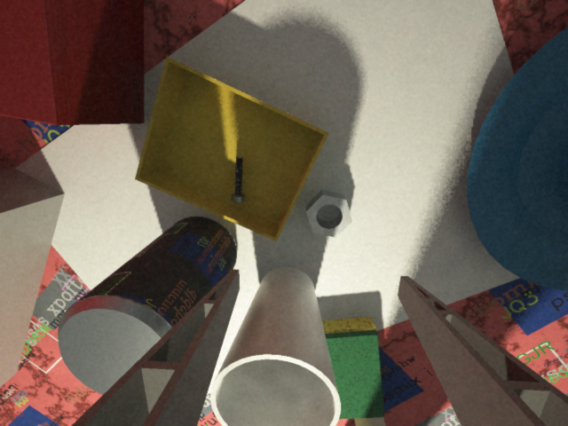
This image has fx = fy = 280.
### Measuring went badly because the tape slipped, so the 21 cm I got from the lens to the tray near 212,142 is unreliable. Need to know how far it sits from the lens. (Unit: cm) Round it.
22 cm

